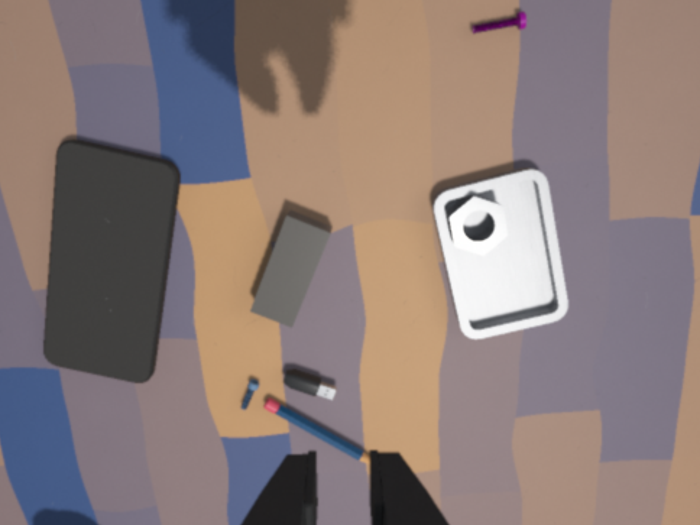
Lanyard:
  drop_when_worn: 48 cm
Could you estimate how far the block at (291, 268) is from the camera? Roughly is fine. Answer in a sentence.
The camera is separated from the block at (291, 268) by 34 cm.
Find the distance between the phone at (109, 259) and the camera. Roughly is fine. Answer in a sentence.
The phone at (109, 259) sits 35 cm from the camera.
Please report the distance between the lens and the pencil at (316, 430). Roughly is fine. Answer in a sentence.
The camera sees the pencil at (316, 430) at a depth of 39 cm.
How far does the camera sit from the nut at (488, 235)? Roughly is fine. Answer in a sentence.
Relative to the camera, the nut at (488, 235) sits at a depth of 33 cm.
